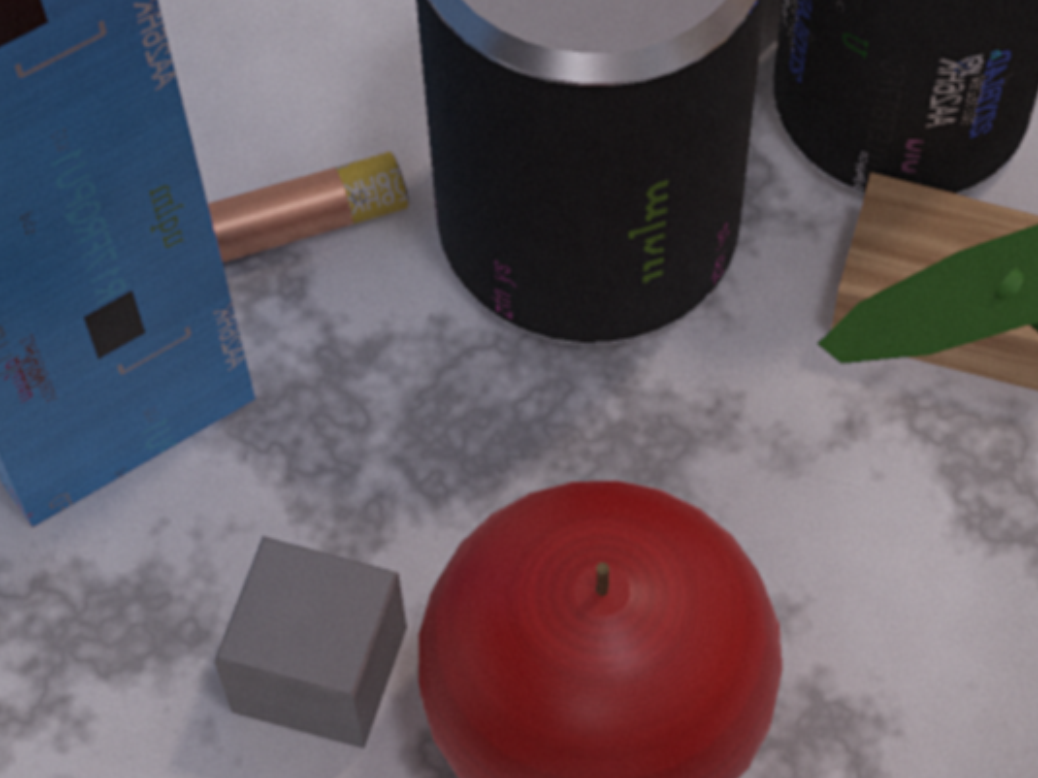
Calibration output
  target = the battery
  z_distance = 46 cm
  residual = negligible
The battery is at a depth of 46 cm.
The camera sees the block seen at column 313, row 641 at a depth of 41 cm.
